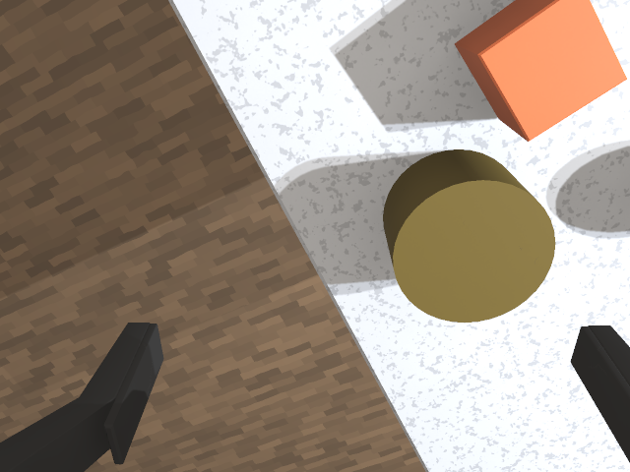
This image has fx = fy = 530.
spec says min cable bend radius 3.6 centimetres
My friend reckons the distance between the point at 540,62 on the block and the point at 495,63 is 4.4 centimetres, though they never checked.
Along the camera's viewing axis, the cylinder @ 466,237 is 18.8 centimetres out.
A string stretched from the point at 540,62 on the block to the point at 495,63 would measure 1.4 centimetres.
